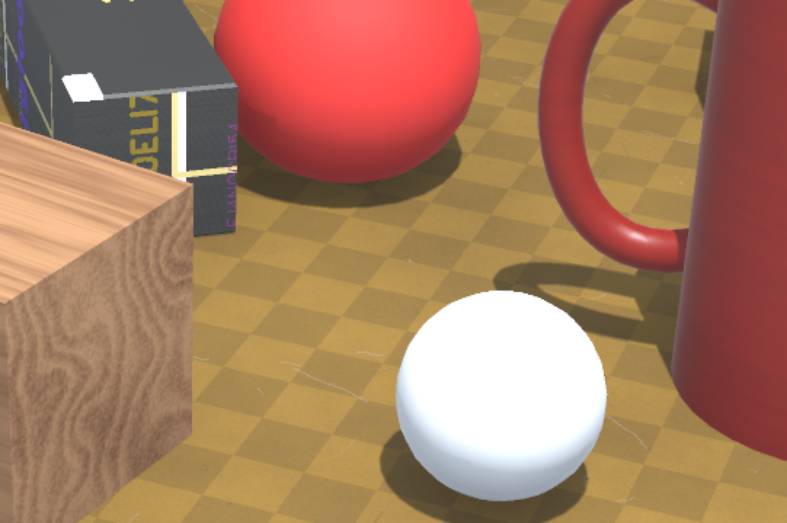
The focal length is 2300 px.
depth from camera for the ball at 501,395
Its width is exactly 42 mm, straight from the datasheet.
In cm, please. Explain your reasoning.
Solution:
True size = 4.2 cm (as stated)
Endpoints: (396, 395), (605, 395)
Size in the image = 605 - 396 = 209 px
Depth = focal length * true size / size in the image = 2300 * 4.2 / 209 = 46.2 cm
